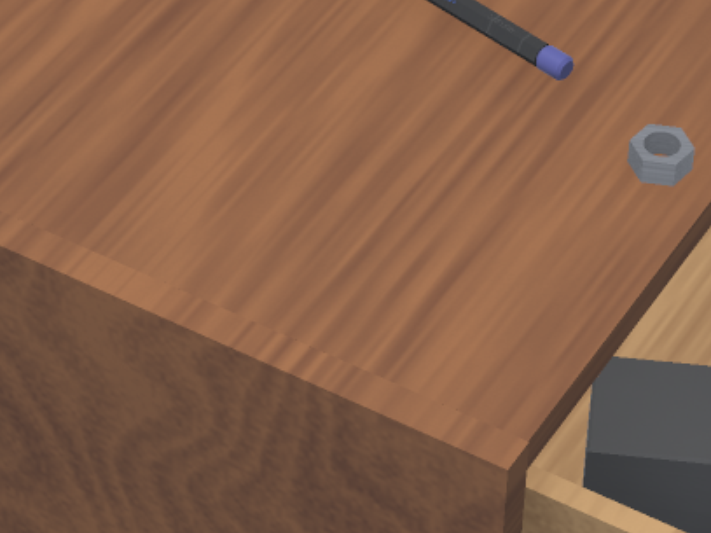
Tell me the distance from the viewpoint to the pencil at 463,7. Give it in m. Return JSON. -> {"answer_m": 1.006}
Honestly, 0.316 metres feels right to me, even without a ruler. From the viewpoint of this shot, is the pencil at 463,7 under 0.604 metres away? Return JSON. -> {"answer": false}
